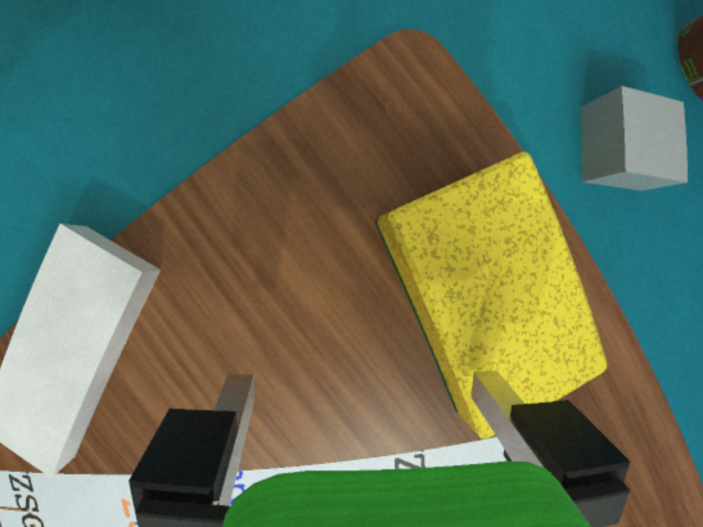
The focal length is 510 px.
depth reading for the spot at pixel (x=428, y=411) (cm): 21.6
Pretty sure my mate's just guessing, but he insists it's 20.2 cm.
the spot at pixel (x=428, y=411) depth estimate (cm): 21.6
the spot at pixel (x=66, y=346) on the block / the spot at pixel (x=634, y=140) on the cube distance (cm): 24.7
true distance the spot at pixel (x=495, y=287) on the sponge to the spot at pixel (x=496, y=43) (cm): 12
